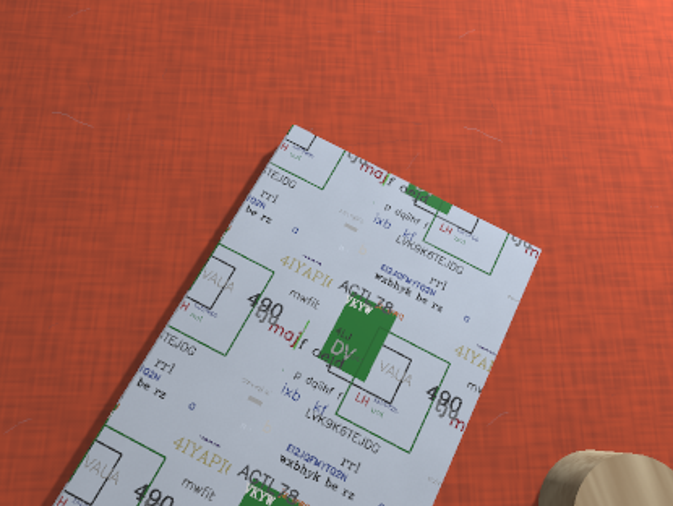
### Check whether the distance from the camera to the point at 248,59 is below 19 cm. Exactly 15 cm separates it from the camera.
Yes

